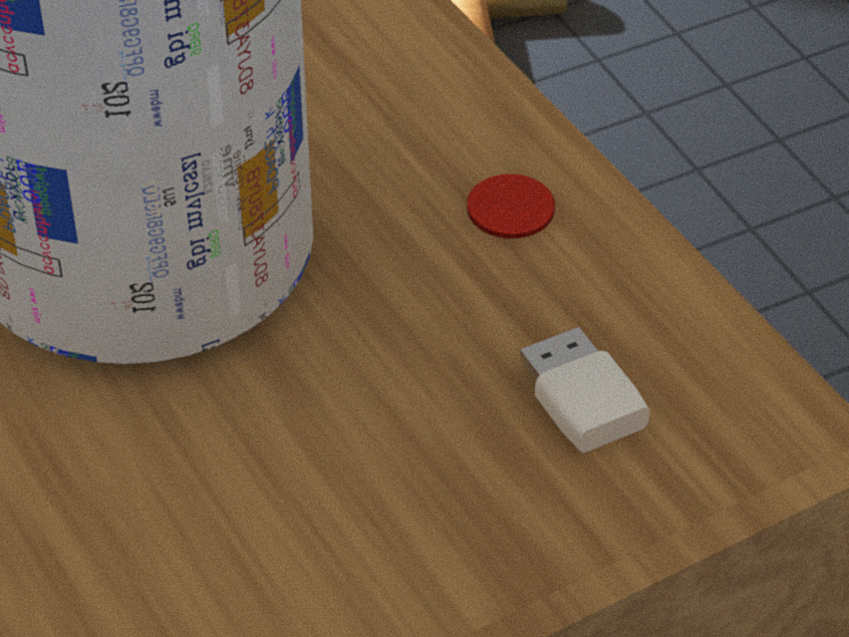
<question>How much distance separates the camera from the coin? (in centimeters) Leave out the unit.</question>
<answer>48.6</answer>
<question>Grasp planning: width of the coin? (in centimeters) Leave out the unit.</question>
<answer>1.9</answer>
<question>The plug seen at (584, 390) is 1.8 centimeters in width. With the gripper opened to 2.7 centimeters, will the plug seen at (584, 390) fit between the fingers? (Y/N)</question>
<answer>Y</answer>
